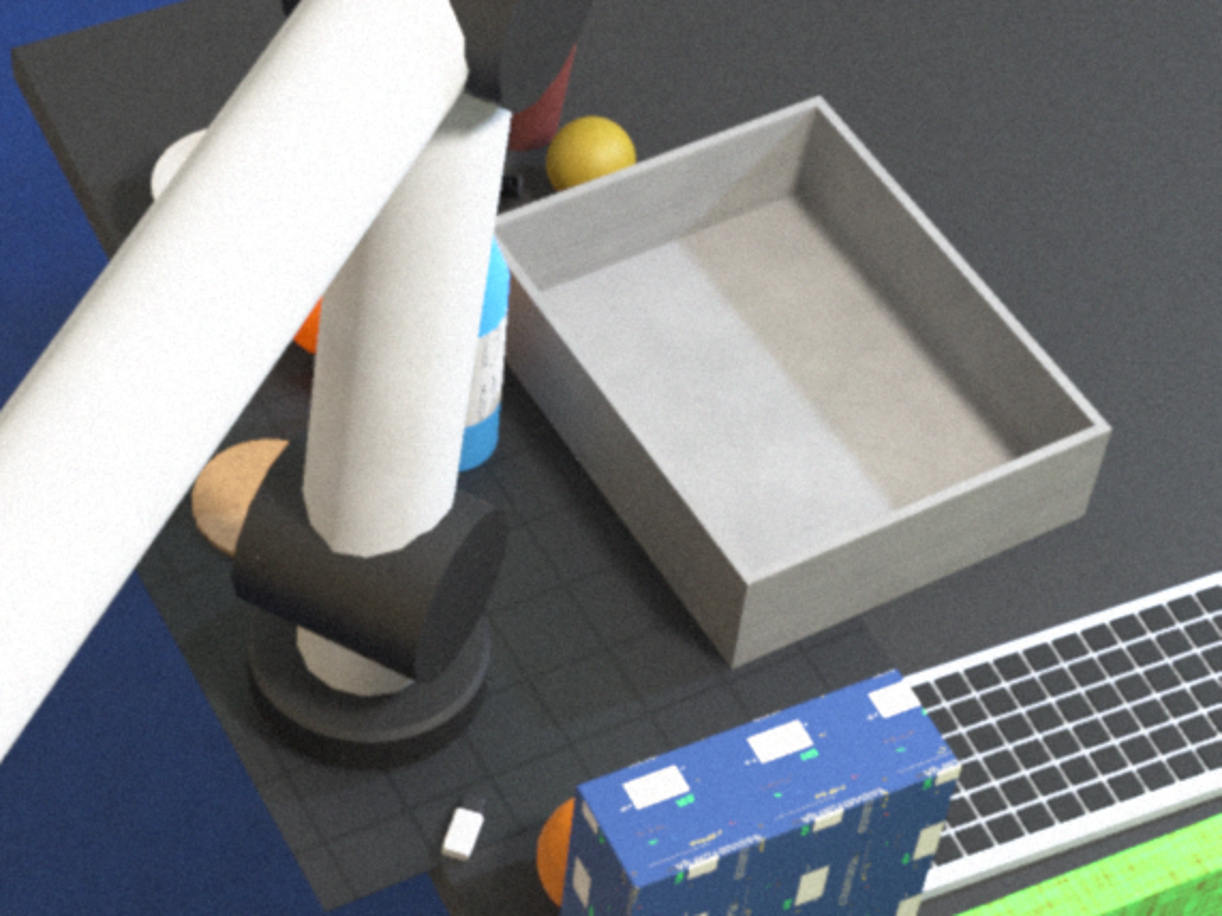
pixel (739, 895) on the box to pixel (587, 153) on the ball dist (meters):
0.66
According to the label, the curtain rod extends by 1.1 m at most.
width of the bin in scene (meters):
0.26
